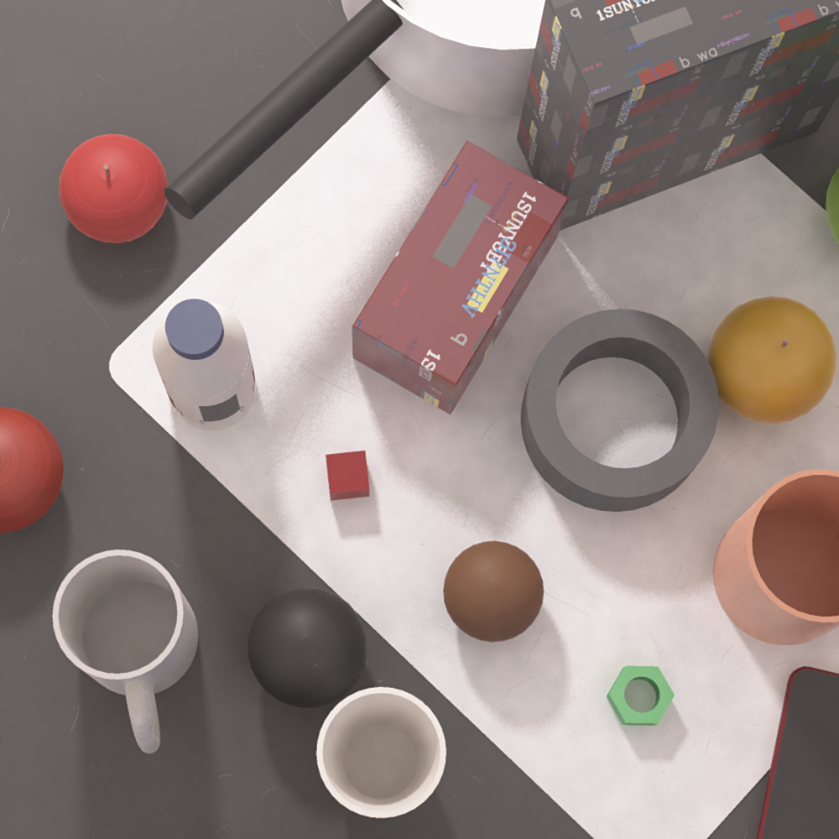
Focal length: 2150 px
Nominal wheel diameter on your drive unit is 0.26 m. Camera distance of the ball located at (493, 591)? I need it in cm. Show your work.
Actual span ≈ 5.6 cm
Endpoints: (443, 591), (543, 591)
Apparent span = 543 − 443 = 100 px
Distance from the camera = focal length × actual span / apparent span = 2150 × 5.6 / 100 = 120.4 cm
